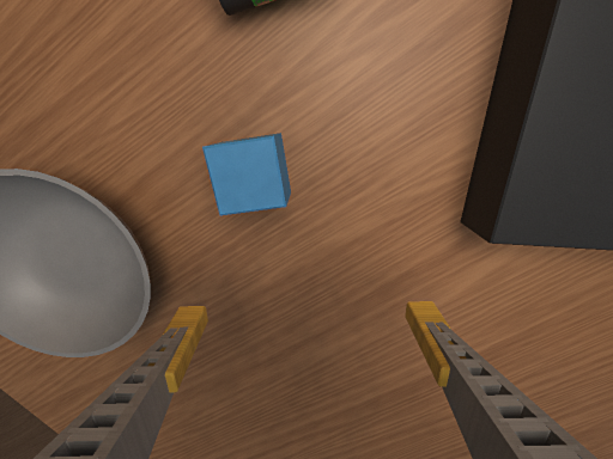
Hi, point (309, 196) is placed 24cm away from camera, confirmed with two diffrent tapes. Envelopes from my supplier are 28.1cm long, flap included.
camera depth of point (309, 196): 24cm
